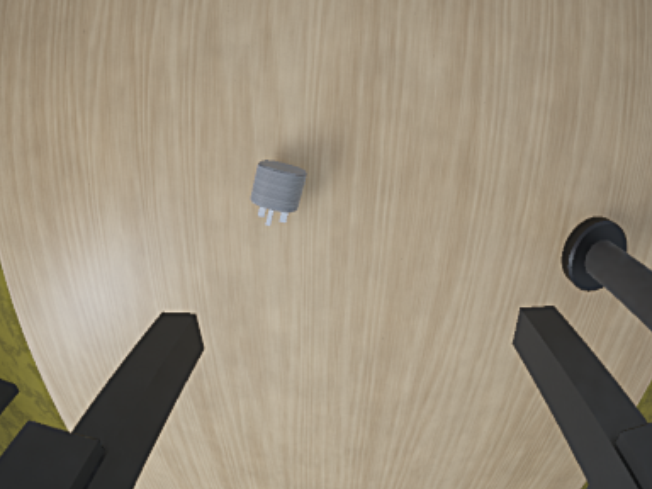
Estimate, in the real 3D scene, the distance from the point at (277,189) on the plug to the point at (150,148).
154 mm
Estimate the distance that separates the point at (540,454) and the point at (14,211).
898 mm
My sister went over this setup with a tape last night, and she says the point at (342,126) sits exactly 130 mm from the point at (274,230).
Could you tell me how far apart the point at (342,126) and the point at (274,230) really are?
130 mm
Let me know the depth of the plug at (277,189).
343 mm
